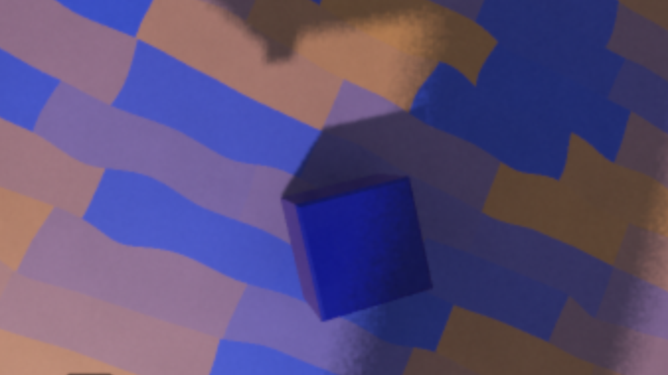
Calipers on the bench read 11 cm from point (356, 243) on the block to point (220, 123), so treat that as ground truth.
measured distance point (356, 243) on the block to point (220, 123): 11 cm
